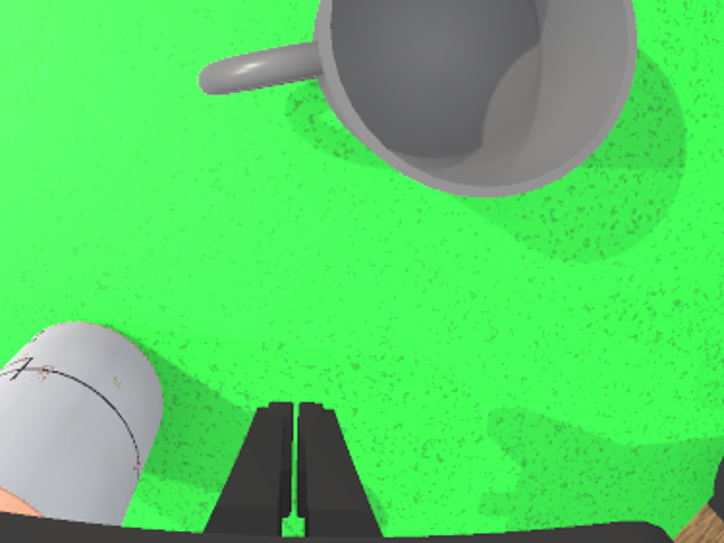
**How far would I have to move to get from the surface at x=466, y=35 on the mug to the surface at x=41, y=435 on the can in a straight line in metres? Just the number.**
0.196

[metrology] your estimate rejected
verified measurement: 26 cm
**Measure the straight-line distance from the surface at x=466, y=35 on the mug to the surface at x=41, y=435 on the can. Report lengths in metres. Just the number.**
0.26

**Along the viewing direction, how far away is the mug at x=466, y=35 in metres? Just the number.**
0.307

